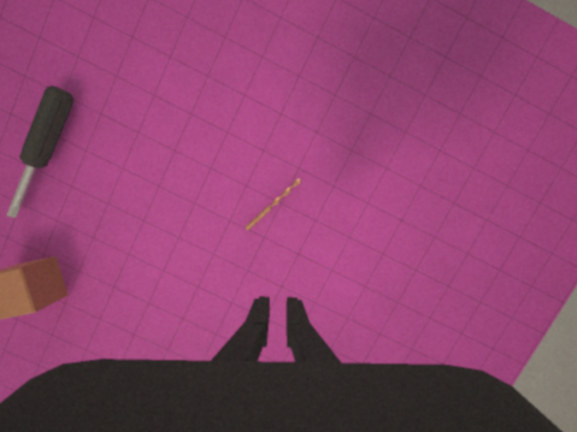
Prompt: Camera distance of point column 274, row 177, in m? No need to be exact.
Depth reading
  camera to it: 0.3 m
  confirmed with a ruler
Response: 0.3 m

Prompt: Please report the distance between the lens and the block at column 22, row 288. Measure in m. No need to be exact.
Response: 0.27 m

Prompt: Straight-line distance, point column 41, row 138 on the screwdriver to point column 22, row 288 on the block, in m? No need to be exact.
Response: 0.14 m

